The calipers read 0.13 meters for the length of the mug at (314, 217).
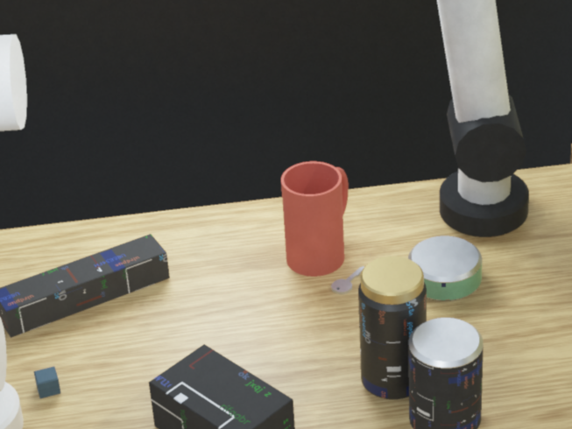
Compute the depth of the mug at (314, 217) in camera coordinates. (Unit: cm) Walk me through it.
Physical size = 13.0 cm (as stated)
Endpoints: (314, 162), (314, 276)
Apparent size = 276 - 162 = 114 px
Focal length ≈ 1520 px
Depth = focal length · physical size / apparent size = 1520 · 13.0 / 114 = 173.3 cm
